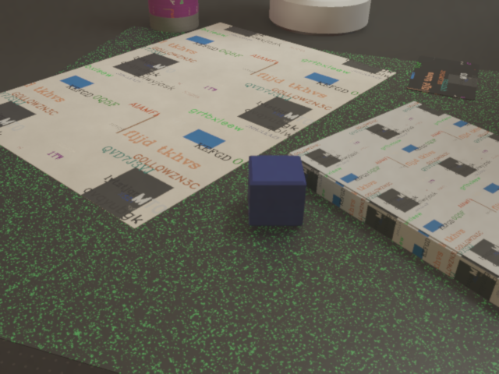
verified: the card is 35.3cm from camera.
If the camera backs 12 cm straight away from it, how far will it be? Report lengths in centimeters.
47.3

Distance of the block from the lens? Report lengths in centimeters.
20.9

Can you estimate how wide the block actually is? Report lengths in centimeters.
2.2

